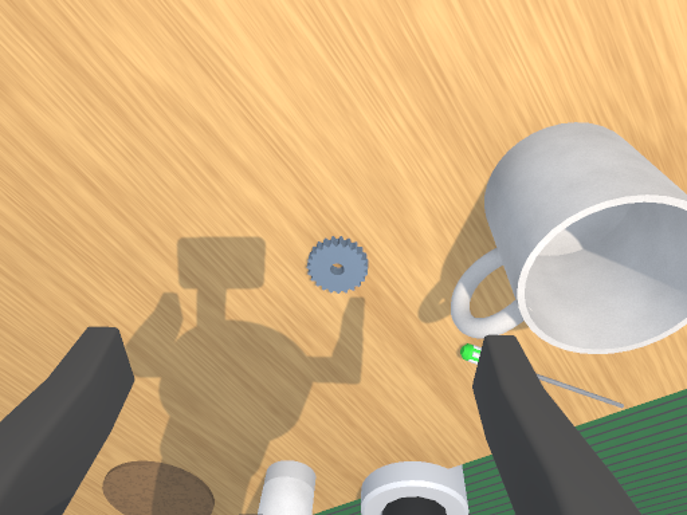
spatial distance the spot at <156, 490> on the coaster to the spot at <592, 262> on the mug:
16 inches
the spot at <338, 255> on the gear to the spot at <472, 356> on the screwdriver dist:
4 inches
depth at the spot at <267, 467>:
17 inches
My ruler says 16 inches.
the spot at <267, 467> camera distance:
16 inches
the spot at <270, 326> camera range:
13 inches
